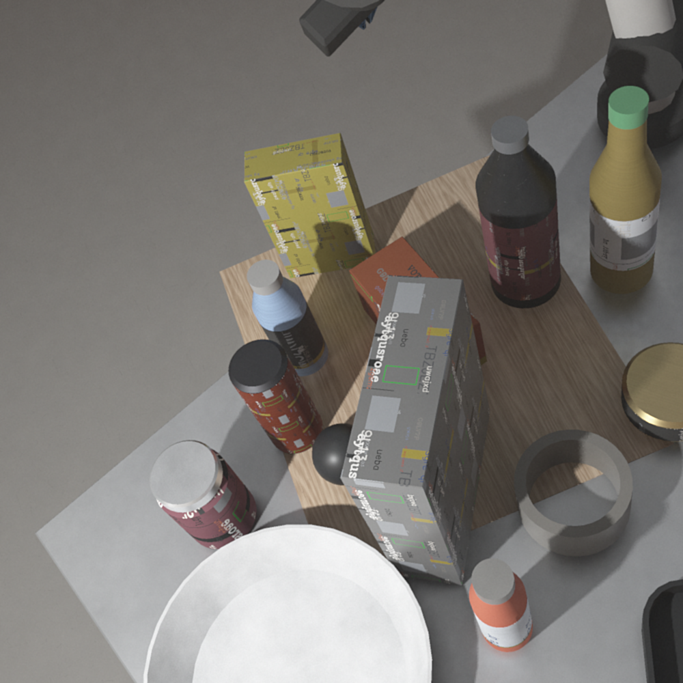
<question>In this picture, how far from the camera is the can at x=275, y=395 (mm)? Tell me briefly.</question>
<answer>About 806 mm.</answer>
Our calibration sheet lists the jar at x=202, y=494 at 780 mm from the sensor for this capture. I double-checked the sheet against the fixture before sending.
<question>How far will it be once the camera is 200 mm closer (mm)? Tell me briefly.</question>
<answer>That comes to 580 mm.</answer>
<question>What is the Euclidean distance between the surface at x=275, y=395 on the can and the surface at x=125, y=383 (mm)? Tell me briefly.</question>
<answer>Straight line: 1258 mm.</answer>
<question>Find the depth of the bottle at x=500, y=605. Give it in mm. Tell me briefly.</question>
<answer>674 mm.</answer>
